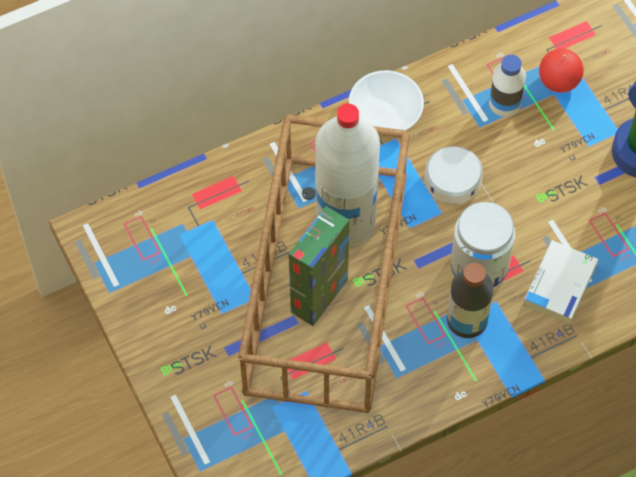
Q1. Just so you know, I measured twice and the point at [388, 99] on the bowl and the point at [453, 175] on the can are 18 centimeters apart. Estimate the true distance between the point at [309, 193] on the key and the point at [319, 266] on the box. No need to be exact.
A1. 26 centimeters

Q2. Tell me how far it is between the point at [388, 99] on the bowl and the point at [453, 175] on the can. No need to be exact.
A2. 18 centimeters

